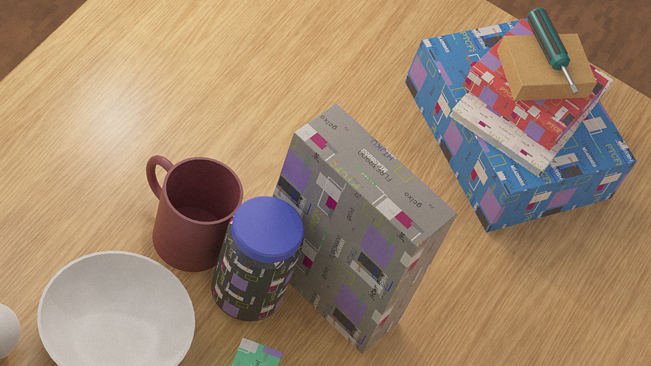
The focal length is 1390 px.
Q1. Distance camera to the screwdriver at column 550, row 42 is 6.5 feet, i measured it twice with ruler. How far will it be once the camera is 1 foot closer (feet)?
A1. 5.5 feet

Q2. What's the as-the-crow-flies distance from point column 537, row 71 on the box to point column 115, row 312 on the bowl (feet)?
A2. 2.2 feet

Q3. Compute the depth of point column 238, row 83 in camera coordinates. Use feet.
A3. 6.9 feet

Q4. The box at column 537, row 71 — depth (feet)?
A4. 6.5 feet

